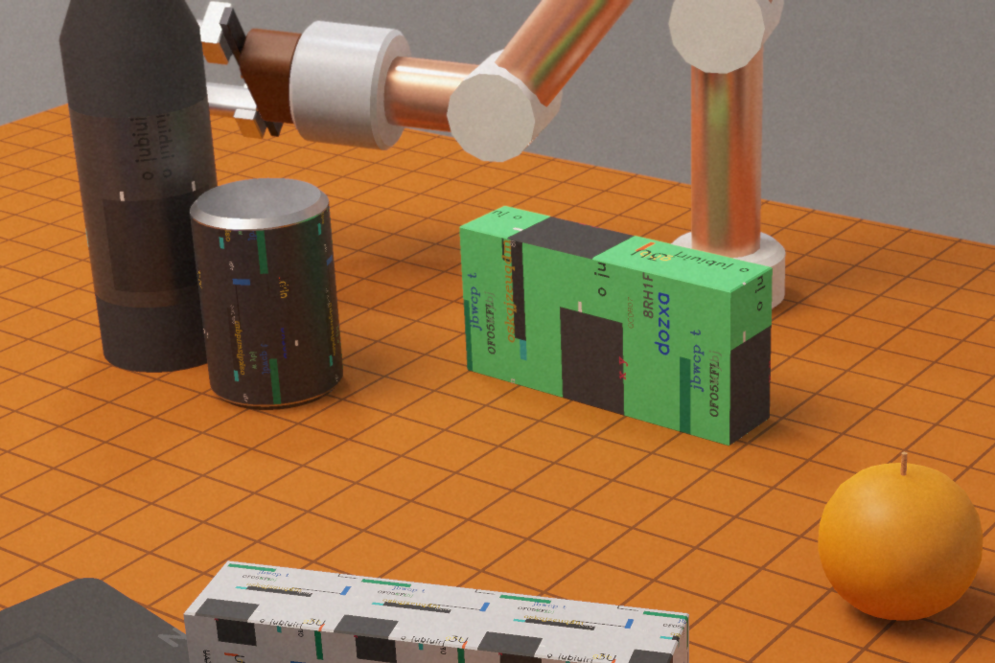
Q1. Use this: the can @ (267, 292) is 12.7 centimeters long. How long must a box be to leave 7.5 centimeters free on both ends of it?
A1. 27.7 centimeters.

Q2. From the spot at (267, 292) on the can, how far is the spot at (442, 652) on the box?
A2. 32.4 centimeters.

